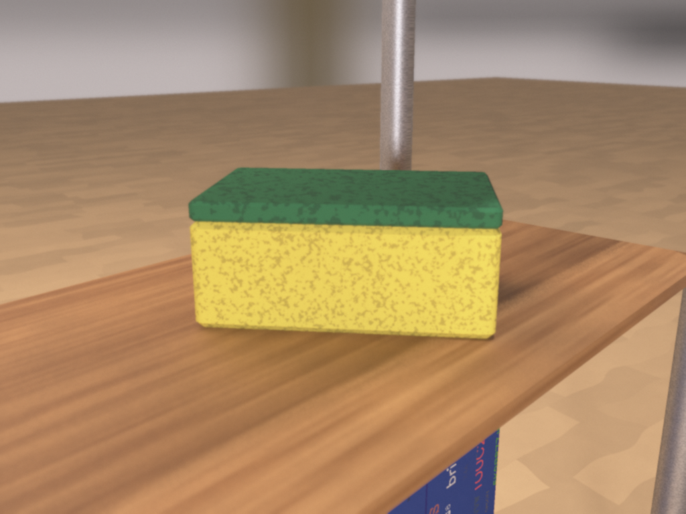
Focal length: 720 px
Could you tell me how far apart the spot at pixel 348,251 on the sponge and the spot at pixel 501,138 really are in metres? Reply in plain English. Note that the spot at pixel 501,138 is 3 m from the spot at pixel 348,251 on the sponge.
I get 3 m.
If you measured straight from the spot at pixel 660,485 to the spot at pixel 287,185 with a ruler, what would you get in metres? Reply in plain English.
I get 0.281 m.
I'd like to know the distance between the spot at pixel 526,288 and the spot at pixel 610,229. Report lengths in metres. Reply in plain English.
Straight line: 1.45 m.
